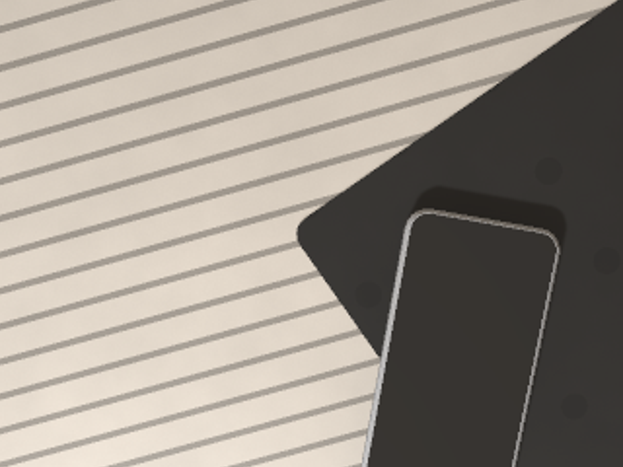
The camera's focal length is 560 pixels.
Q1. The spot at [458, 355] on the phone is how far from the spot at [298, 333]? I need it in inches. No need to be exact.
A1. 3

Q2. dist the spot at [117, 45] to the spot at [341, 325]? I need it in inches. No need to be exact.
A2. 6

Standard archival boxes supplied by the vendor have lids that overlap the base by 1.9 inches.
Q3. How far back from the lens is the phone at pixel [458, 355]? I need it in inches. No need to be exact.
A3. 10

